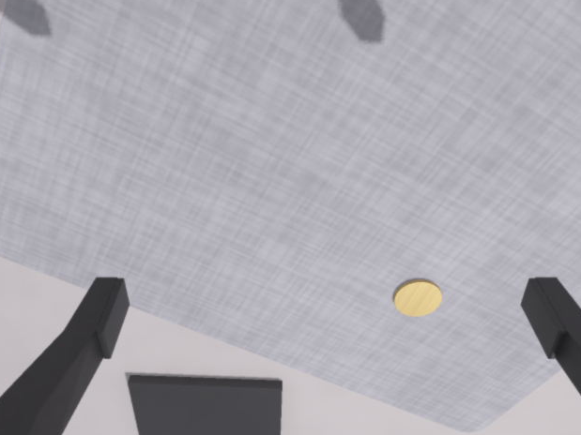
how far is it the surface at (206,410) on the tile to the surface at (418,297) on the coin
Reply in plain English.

Taking depth into account, the surface at (206,410) on the tile and the surface at (418,297) on the coin are 14.4 cm apart.

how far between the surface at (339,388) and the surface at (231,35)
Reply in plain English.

The vector from the surface at (339,388) to the surface at (231,35) has a length of 20.8 cm.

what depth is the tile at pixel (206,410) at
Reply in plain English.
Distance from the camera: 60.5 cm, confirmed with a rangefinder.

In camera coordinates, the tile at pixel (206,410) has a depth of 60.5 cm.

